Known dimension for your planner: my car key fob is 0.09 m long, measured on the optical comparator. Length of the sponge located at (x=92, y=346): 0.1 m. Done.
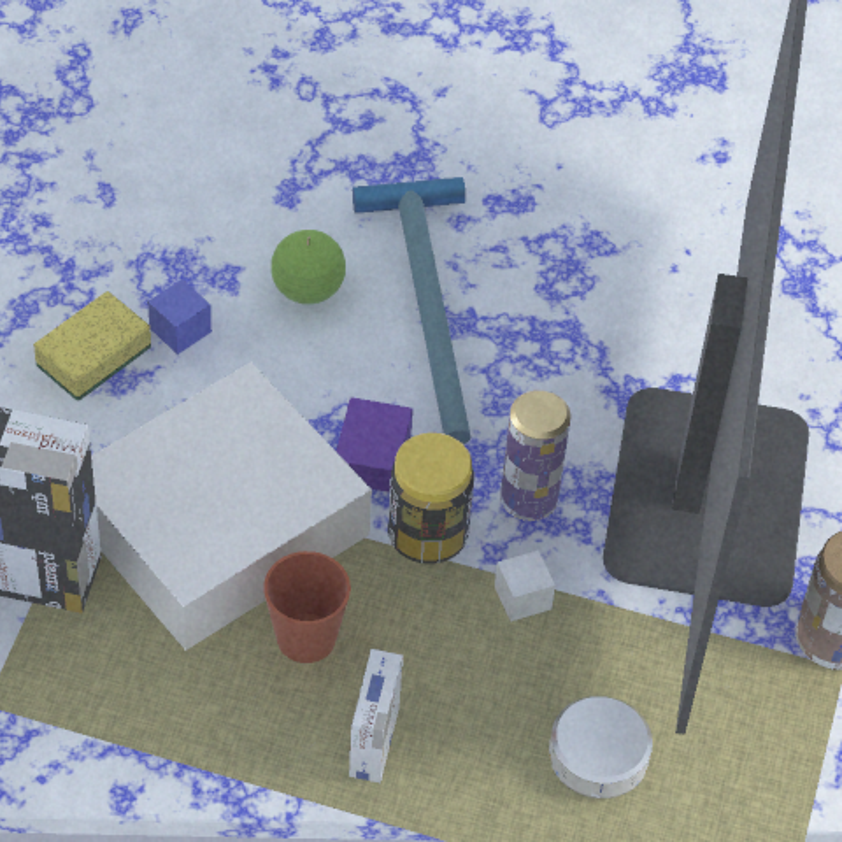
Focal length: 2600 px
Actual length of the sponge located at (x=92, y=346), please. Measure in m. 0.1 m
